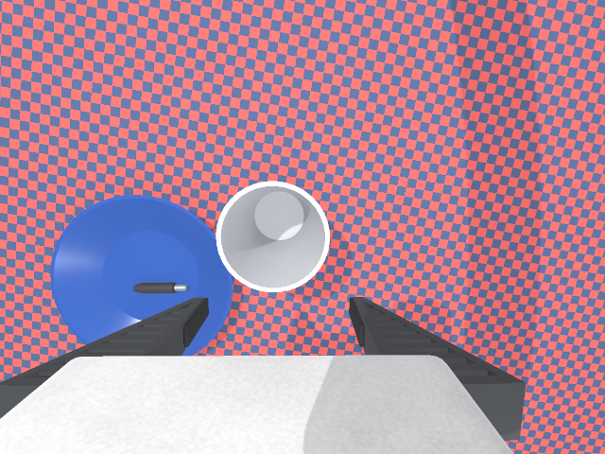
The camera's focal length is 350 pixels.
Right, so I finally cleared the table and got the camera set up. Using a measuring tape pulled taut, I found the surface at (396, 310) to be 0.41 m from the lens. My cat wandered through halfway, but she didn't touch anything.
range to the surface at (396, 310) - 0.41 m
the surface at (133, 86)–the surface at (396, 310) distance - 0.373 m
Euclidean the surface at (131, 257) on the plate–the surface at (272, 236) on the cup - 0.156 m
